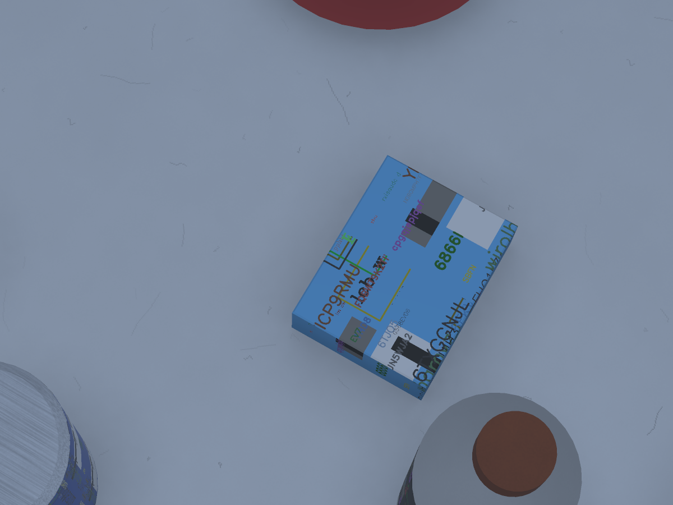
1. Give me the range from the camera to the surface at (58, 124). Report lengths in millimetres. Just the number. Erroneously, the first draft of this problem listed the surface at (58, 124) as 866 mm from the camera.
810
